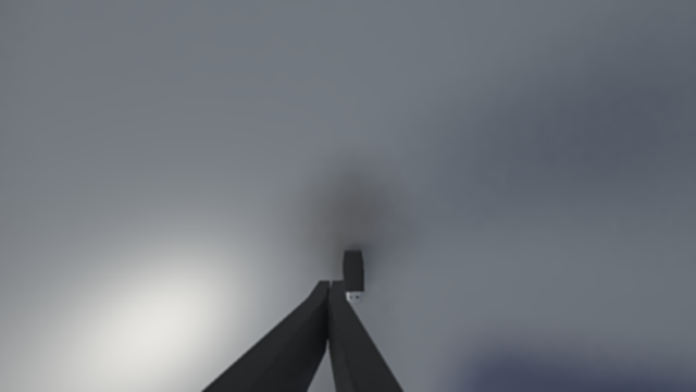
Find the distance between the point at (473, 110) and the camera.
about 6.2 inches
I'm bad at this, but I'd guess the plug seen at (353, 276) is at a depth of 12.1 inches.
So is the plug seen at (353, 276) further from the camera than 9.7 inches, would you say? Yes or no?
no
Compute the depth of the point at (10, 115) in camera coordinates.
about 6.4 inches
